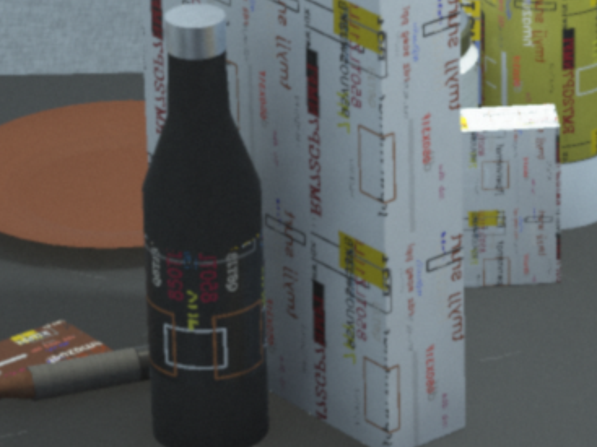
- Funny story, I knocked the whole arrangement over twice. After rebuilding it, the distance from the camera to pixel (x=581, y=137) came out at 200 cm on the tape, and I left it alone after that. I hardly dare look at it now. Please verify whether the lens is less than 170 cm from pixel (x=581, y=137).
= No.
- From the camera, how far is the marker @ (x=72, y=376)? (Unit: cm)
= 189
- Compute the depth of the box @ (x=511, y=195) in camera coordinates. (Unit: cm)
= 195
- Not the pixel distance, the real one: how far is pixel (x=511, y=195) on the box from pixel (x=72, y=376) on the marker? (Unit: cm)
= 19
